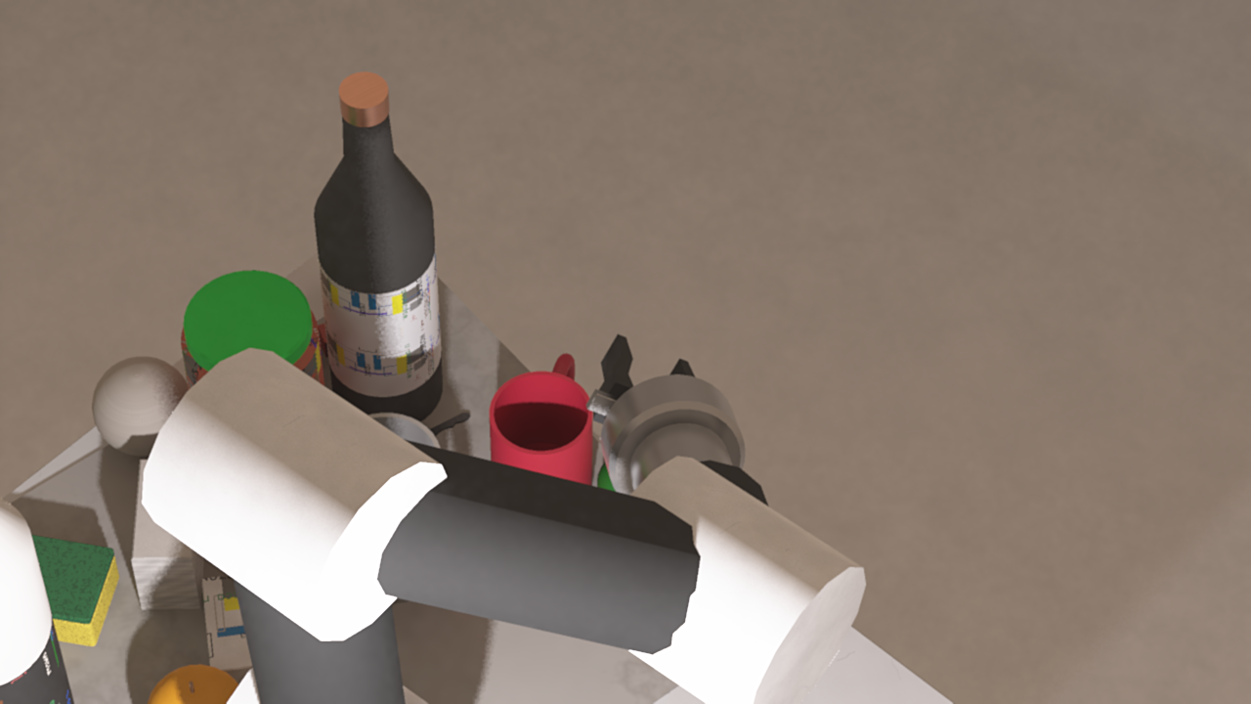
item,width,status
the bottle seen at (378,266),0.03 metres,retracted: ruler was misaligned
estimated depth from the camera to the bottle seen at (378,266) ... 1.89 metres
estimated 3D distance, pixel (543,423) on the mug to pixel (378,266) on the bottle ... 0.18 metres
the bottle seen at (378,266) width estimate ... 0.07 metres
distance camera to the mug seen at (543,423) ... 2 metres
